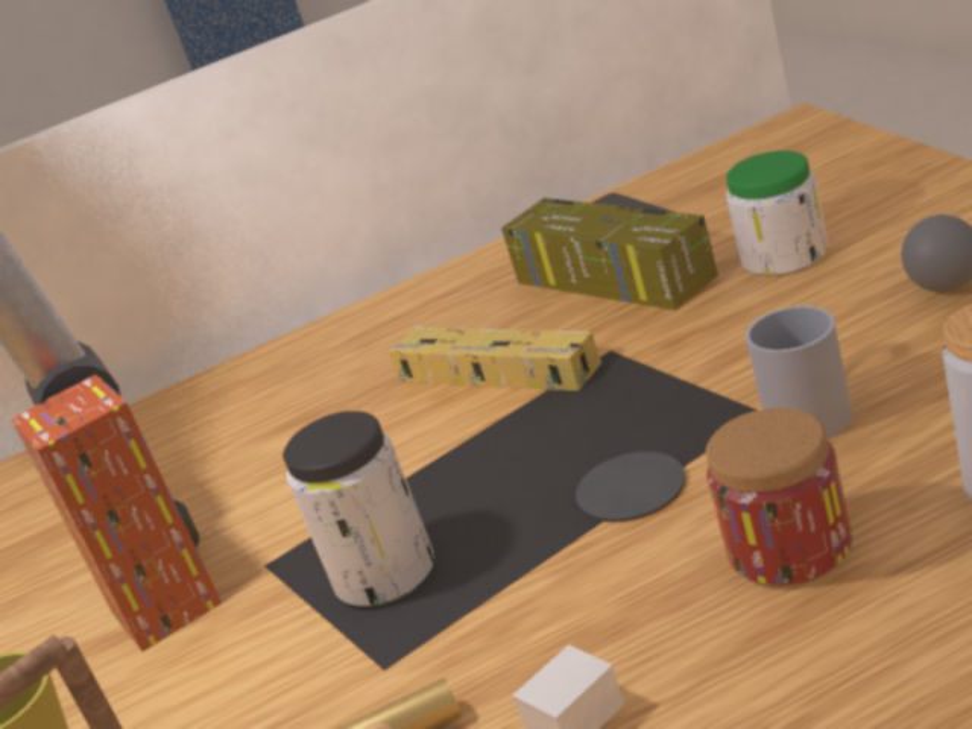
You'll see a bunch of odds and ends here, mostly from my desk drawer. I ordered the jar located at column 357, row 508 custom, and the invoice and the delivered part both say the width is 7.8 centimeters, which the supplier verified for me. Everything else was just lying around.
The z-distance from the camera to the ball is 120.9 centimeters.
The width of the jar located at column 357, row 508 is 7.8 centimeters.
